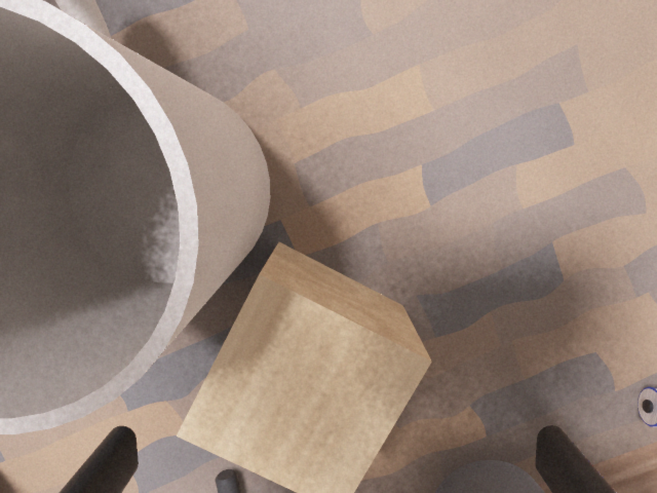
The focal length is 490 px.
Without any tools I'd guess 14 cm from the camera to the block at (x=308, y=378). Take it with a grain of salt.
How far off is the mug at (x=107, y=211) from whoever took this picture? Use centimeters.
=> 17.3 centimetres
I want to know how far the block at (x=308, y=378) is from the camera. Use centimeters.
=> 13.2 centimetres
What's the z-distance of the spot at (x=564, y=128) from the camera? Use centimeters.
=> 17.2 centimetres
